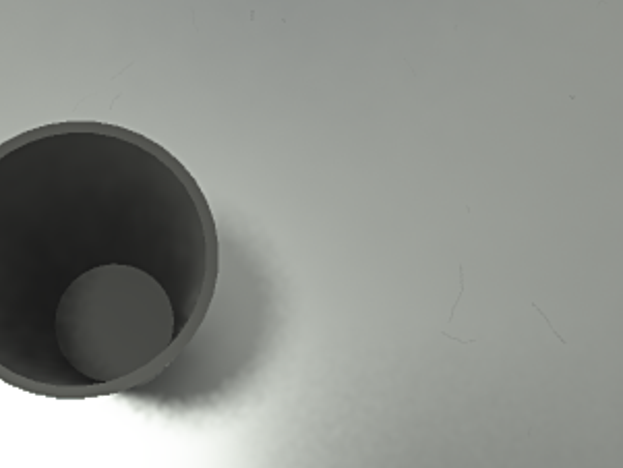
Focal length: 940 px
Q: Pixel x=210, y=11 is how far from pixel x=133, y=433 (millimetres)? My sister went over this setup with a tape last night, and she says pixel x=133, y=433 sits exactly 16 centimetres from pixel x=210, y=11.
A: 160
